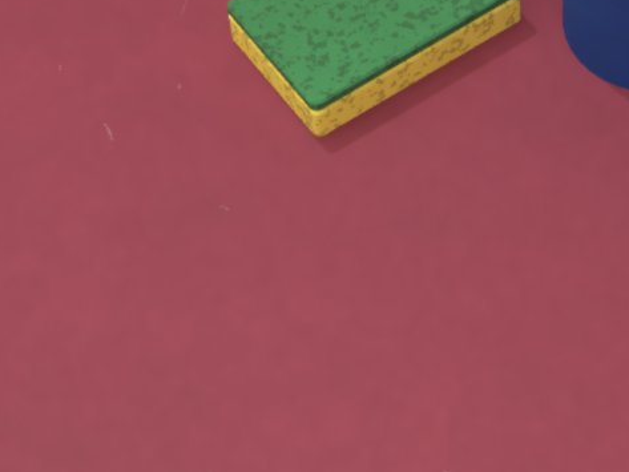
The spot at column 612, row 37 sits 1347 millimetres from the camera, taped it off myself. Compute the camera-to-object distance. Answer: 1347 millimetres
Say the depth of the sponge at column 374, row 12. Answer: about 1378 millimetres
